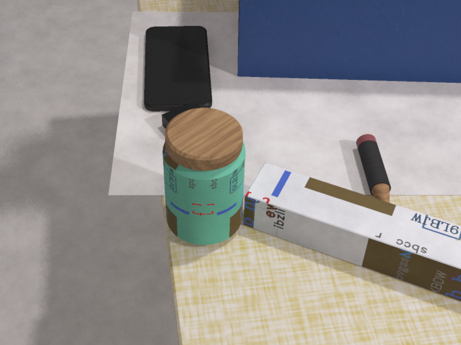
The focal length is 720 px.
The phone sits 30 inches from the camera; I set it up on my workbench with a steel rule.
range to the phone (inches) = 30
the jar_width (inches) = 2.5
